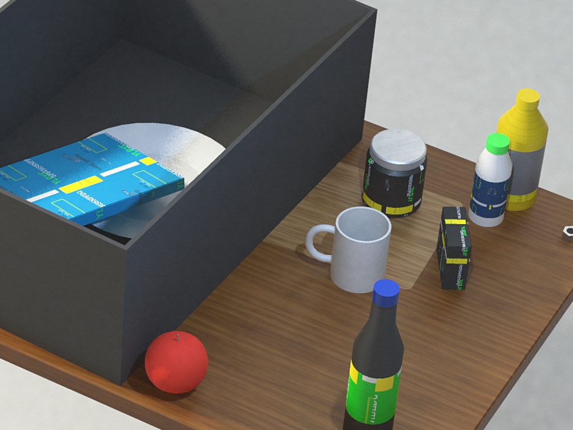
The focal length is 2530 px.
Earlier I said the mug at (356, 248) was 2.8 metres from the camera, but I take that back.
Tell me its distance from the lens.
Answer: 3.21 metres
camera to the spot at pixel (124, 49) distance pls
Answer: 3.61 metres
